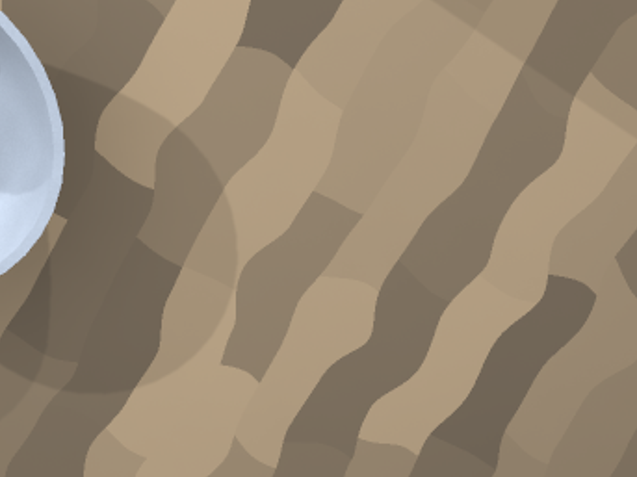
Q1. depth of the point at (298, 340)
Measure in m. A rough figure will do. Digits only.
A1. 0.28

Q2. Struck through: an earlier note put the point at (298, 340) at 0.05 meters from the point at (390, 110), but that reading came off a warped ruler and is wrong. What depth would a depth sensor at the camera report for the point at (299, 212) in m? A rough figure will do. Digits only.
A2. 0.27

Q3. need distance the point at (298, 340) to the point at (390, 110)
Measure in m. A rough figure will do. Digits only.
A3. 0.08

